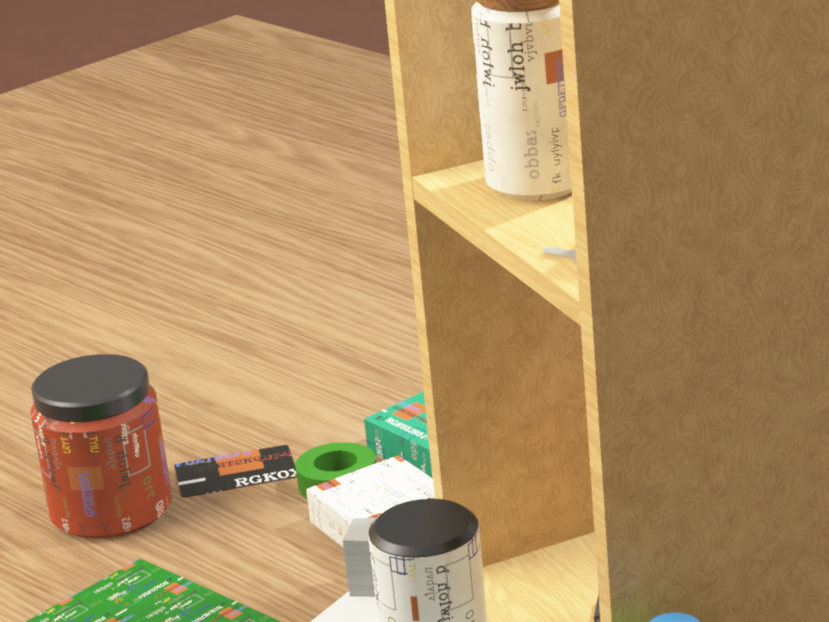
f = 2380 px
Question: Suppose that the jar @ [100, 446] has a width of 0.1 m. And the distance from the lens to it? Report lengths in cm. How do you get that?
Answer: True size = 10.0 cm (from the question)
Edges: (39, 457), (162, 435)
Size in pixels = √((162 − 39)² + (457 − 435)²) = 125 px
Depth = focal length × true size / size in pixels = 2380 × 10.0 / 125 = 190.4 cm
